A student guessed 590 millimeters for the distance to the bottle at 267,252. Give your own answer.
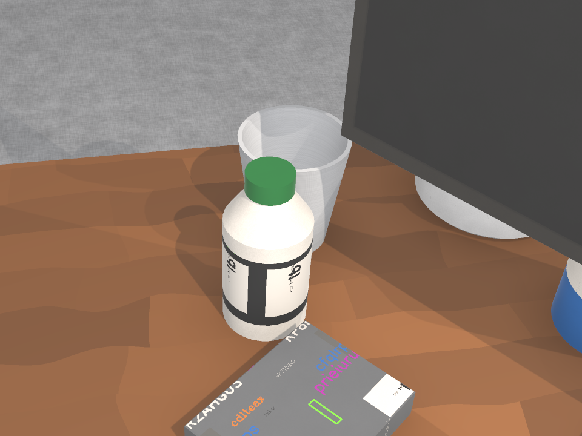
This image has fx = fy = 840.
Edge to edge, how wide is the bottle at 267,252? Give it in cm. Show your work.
Distance ~ 50.8 cm
Opposite edges: (222, 248), (311, 248)
Span in the image = 311 - 222 = 89 px
Physical span = distance * span in the image / focal length = 50.8 * 89 / 840 = 5.4 cm
